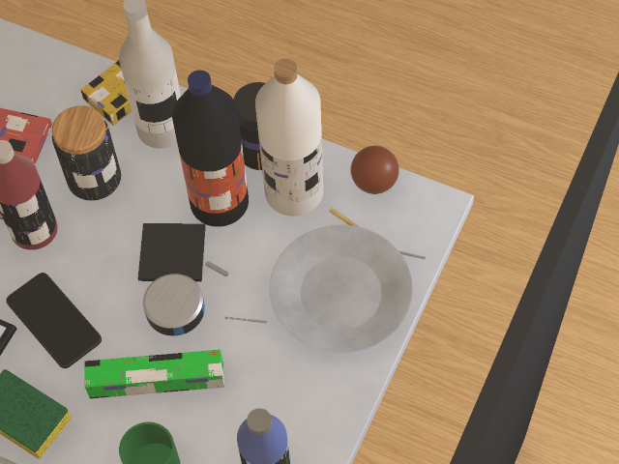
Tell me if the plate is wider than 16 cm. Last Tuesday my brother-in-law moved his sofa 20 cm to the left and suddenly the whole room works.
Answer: yes
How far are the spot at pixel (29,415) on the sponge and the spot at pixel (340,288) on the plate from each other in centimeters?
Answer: 47 cm
